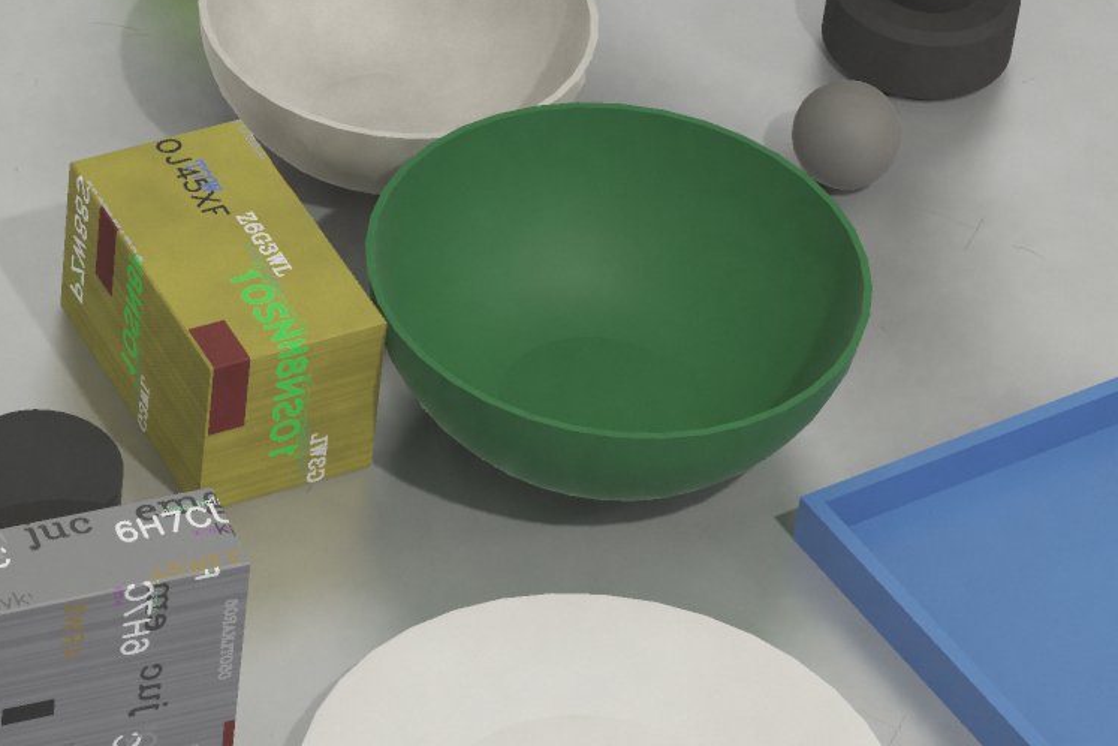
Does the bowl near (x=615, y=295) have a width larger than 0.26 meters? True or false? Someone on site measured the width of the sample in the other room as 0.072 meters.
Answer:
False.
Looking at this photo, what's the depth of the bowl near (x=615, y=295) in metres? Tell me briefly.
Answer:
2.34 meters.
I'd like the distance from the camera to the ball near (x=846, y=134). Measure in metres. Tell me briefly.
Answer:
Maybe 2.38 meters.
